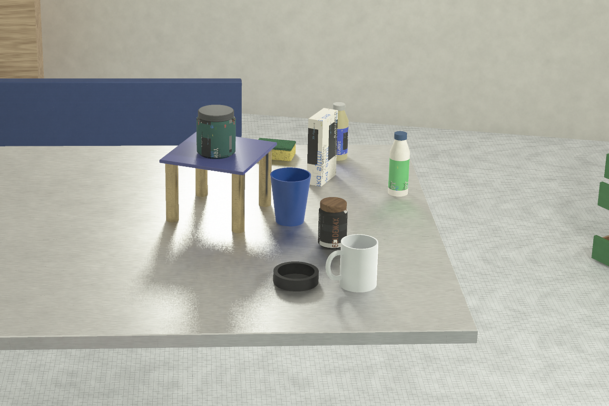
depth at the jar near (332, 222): 10 ft.
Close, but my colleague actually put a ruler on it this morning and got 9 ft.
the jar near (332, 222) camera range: 9 ft.
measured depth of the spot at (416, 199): 10 ft.
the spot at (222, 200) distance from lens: 10 ft.
